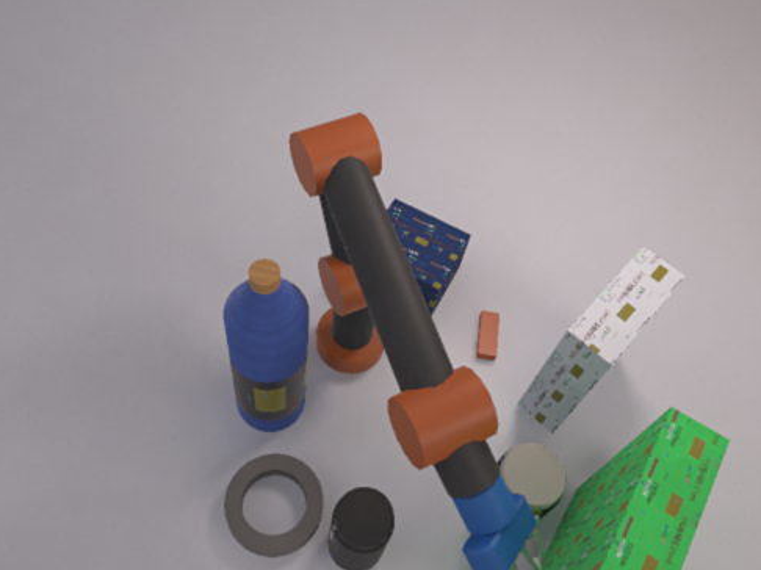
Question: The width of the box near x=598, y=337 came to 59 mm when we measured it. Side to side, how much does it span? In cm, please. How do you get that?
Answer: Physical size = 5.9 cm (from the question)
So the width is 5.9 cm.
